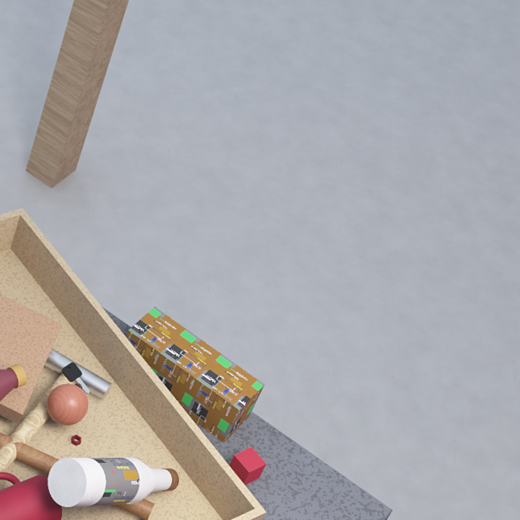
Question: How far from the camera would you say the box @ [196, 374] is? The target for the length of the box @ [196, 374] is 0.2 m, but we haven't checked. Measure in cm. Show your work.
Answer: Actual span ≈ 20.8 cm
Endpoints: (128, 329), (249, 417)
Apparent span = √((249 - 128)² + (417 - 329)²) = 150 px
Focal length ≈ 1590 px
Depth = focal length × actual span / apparent span = 1590 × 20.8 / 150 = 220.5 cm
